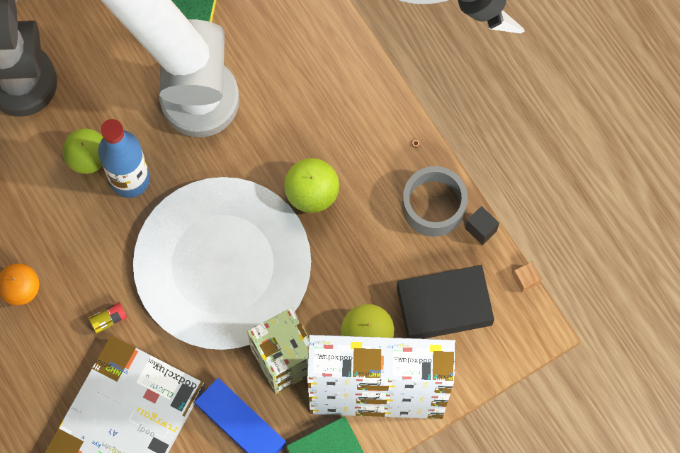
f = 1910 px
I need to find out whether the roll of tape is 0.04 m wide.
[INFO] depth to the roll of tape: 2.8 m
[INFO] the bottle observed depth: 2.67 m
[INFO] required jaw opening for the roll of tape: 0.09 m
